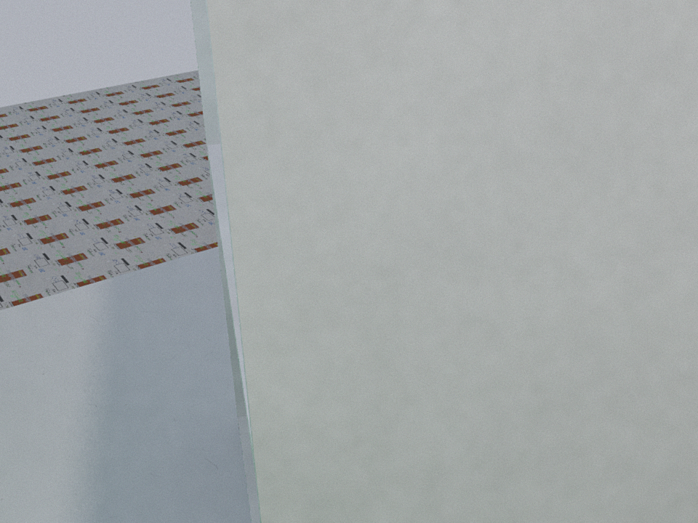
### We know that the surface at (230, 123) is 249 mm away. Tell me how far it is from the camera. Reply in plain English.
It's 249 mm.

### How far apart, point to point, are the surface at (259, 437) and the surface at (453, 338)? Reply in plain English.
Straight line: 72 mm.

